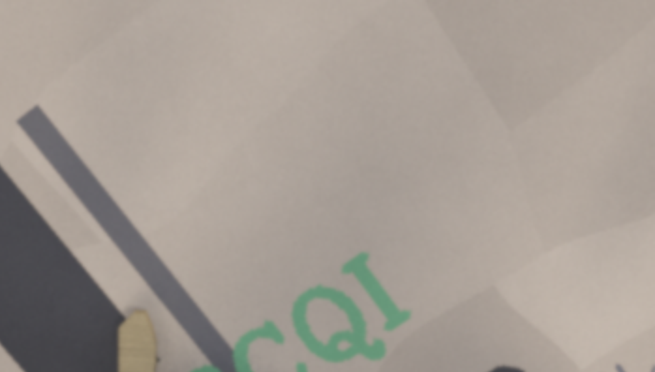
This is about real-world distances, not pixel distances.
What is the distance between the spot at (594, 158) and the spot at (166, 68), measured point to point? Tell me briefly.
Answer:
Roughly 75 mm.
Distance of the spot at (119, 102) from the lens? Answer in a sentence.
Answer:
It's about 146 mm away.
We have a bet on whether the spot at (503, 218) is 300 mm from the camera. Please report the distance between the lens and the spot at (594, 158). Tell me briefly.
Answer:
Around 148 mm.
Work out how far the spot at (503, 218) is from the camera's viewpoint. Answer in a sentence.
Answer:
The depth is 150 mm.
